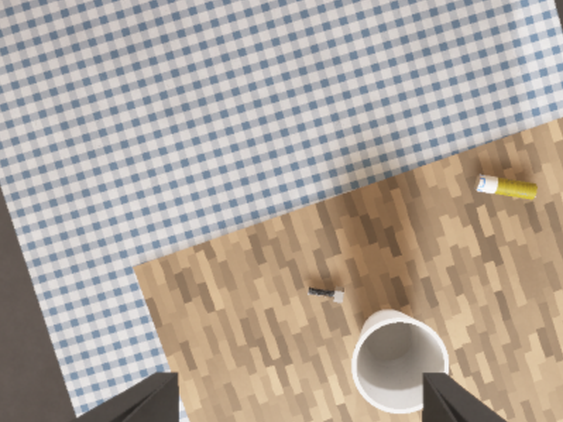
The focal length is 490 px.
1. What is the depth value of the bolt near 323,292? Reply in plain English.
Depth: 42.2 cm.
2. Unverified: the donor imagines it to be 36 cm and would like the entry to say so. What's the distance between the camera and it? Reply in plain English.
Around 42.2 cm.
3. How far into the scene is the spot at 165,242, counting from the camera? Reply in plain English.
It's about 45.3 cm away.
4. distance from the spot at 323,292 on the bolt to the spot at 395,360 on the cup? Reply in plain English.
It's about 8.8 cm.
